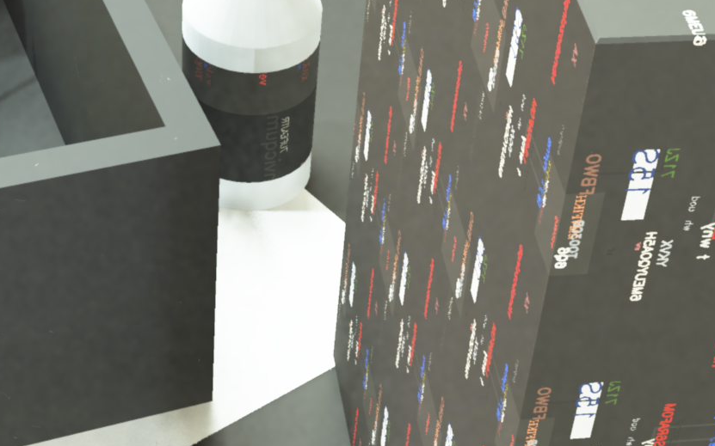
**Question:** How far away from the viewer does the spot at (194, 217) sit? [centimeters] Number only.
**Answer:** 58

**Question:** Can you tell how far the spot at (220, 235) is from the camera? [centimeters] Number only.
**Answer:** 71

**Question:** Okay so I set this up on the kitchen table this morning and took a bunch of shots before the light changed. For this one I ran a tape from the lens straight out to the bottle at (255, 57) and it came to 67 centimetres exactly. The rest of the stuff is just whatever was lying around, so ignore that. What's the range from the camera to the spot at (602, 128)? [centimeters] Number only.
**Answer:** 34

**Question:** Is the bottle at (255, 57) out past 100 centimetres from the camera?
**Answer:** no

